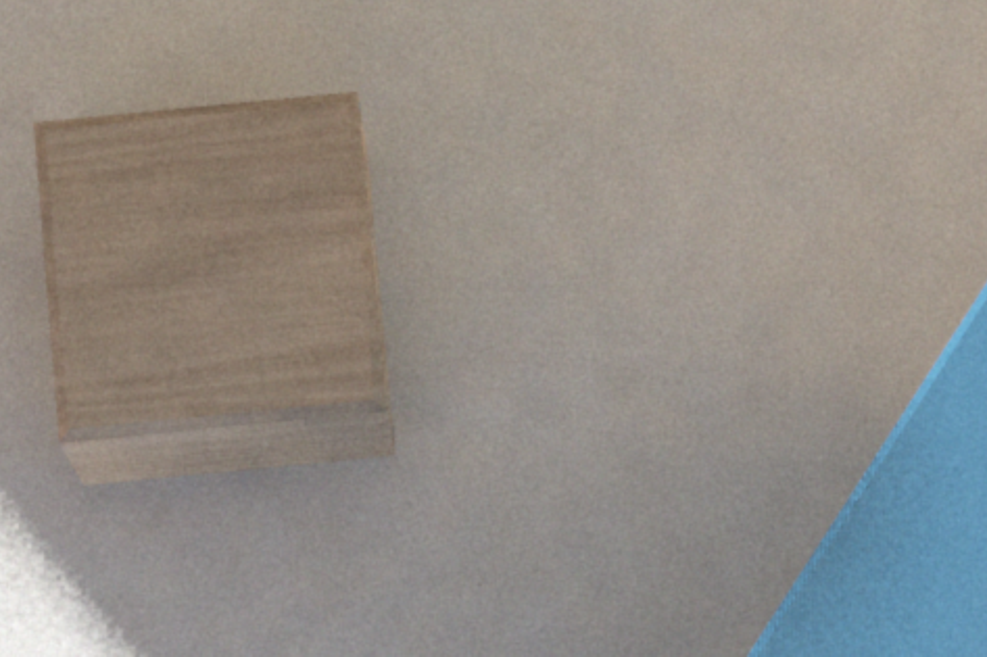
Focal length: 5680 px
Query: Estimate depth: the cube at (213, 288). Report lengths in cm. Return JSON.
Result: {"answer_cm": 68.4}
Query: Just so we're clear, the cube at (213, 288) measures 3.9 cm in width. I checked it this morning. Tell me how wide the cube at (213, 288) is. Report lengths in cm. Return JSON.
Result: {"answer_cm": 3.9}
